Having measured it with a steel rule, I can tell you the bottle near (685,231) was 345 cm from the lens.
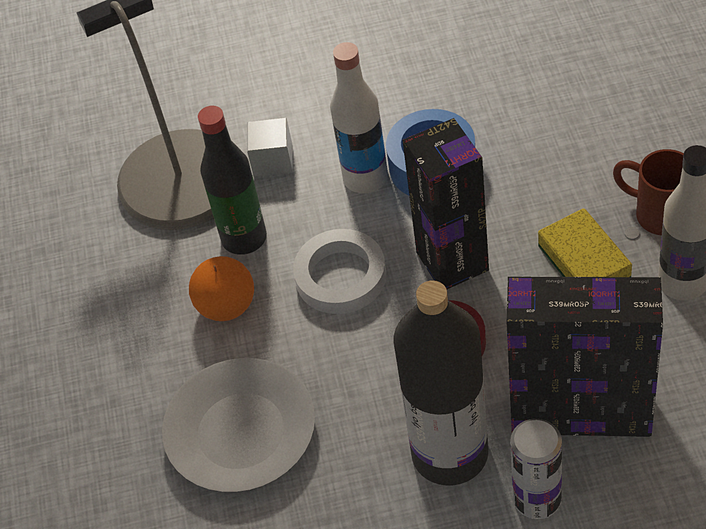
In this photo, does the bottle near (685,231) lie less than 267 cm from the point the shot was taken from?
No.
